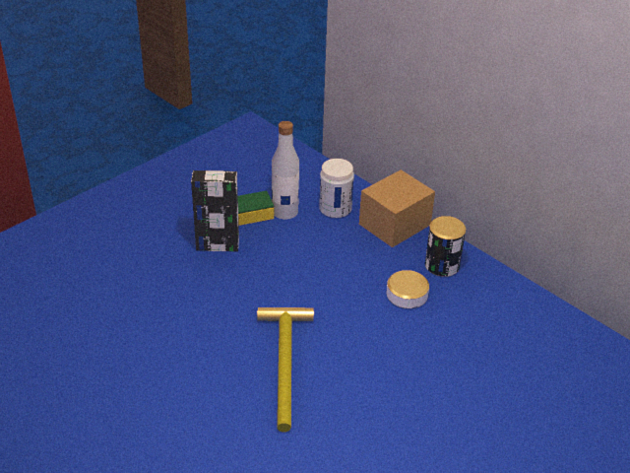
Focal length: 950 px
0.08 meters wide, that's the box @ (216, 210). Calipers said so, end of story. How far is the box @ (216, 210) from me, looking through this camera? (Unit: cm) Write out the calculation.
Actual size = 8.0 cm (your figure)
Edge pixels: (193, 211), (237, 210)
Size in pixels = √((237 − 193)² + (211 − 210)²) = 44 px
Depth = focal length × actual size ÷ size in pixels = 950 × 8.0 ÷ 44 = 172.7 cm
